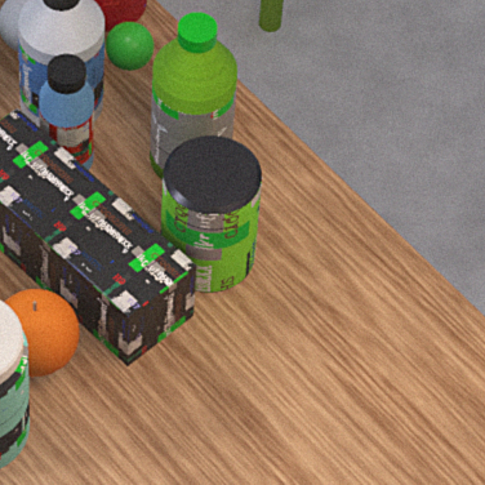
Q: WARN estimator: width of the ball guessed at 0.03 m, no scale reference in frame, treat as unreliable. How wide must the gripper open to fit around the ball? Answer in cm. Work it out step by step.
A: Distance ≈ 226.8 cm
Opposite edges: (106, 46), (154, 46)
Apparent span = 154 − 106 = 48 px
Focal length ≈ 2810 px
Real span = distance × apparent span ÷ focal length = 226.8 × 48 ÷ 2810 = 3.9 cm
